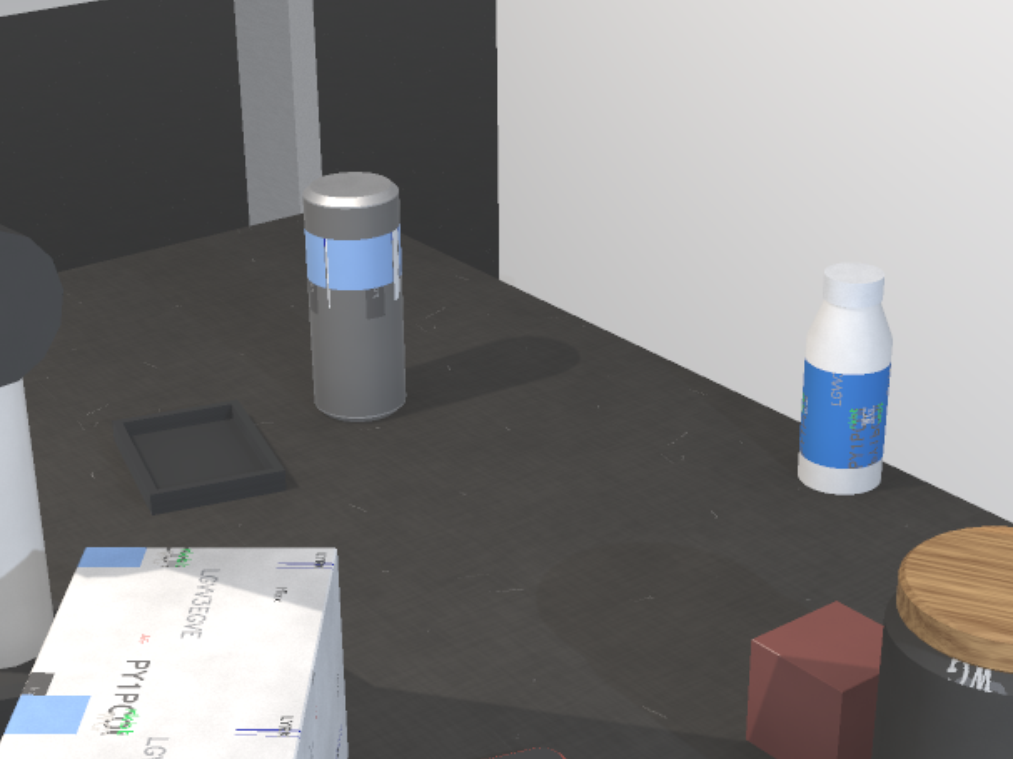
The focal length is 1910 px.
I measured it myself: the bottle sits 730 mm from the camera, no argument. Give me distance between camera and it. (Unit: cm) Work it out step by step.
Distance = 73.0 cm (as stated)
So the depth is 73.0 cm.
